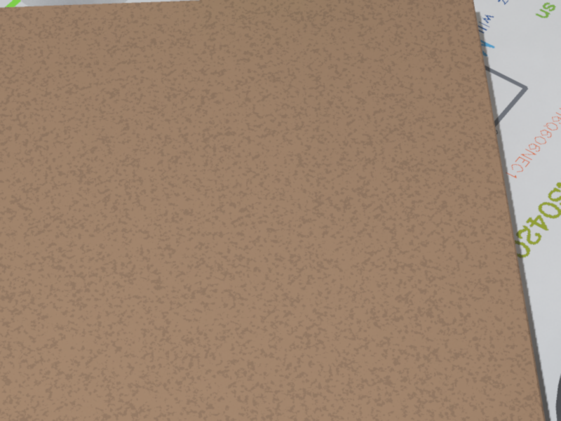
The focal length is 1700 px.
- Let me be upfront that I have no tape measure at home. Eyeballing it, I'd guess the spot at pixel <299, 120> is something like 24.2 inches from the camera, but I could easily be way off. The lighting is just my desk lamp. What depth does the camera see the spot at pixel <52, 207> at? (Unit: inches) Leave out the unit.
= 27.2
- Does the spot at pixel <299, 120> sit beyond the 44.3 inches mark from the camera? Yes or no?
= No.
